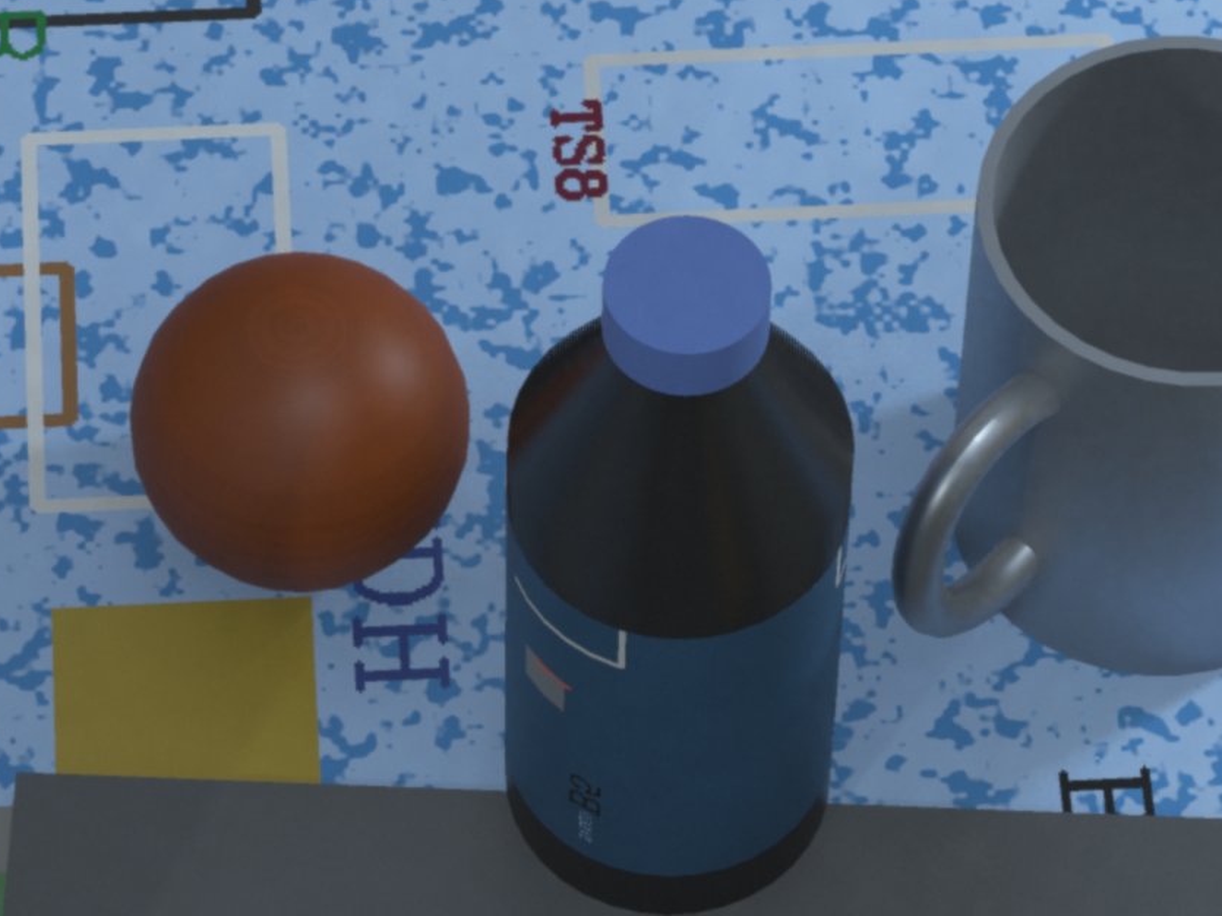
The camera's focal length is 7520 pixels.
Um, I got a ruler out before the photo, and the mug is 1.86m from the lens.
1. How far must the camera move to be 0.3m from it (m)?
1.56m
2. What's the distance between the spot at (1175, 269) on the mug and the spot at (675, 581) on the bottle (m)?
0.24m
